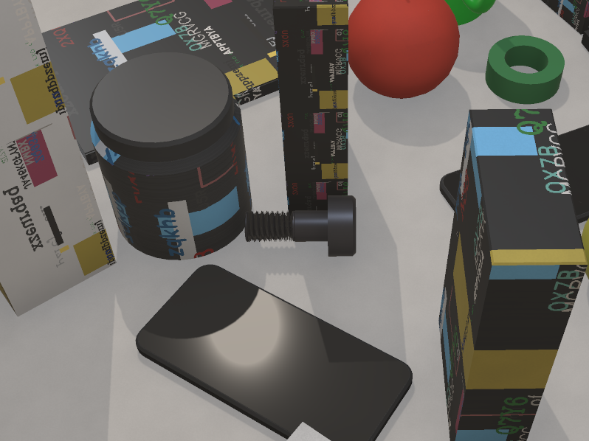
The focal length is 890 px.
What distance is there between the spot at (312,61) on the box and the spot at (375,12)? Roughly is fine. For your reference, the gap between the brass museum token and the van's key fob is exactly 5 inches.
6 inches.
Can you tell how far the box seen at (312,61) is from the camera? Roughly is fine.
19 inches.
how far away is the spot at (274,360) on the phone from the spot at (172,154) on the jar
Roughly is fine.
5 inches.
